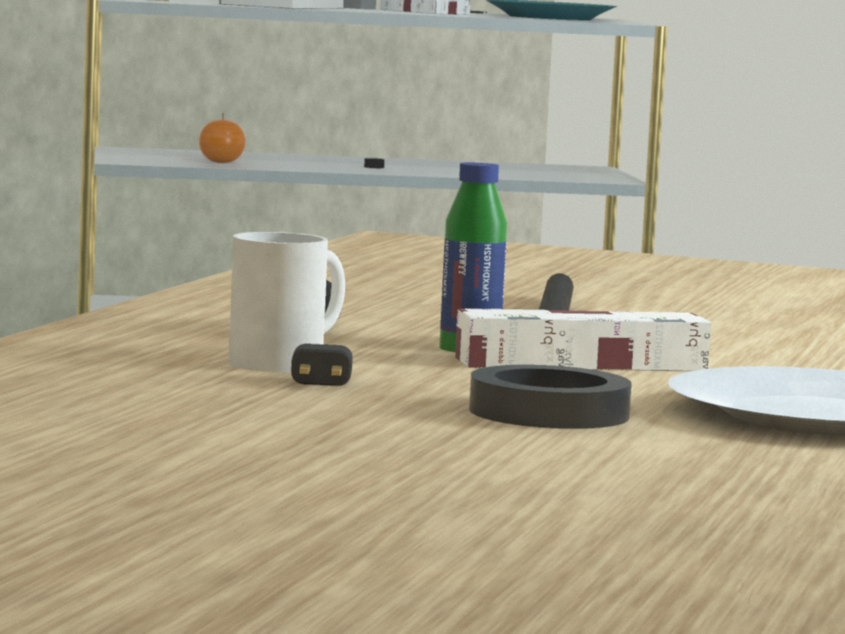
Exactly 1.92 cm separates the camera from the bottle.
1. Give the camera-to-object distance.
Roughly 1.92 m. The 1.92 cm figure must have the wrong number or unit.
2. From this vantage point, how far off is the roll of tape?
Approx. 1.64 m.
